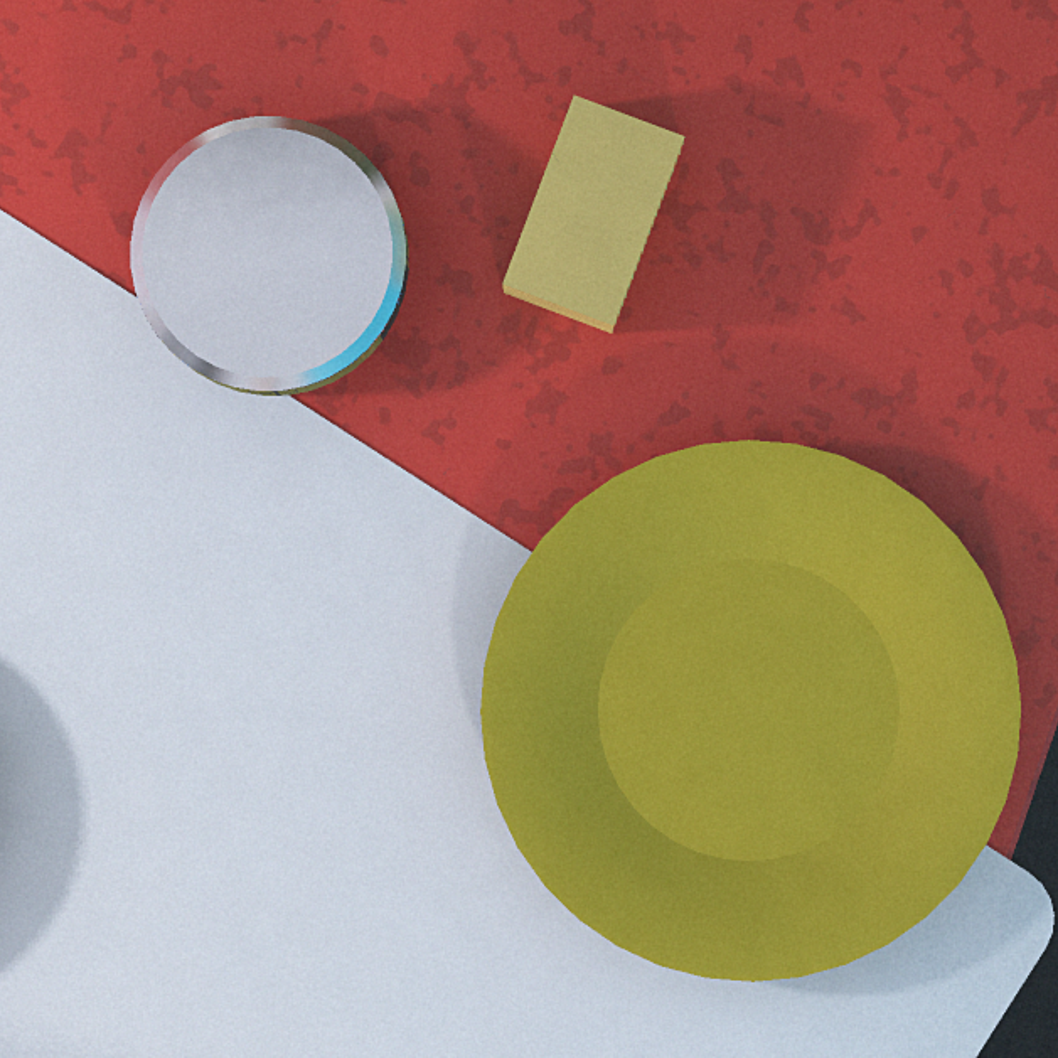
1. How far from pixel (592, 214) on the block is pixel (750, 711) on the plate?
0.16 m
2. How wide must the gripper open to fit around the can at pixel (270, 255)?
0.09 m
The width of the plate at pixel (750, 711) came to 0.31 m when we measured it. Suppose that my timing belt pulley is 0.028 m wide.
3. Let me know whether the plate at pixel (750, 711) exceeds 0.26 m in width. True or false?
true
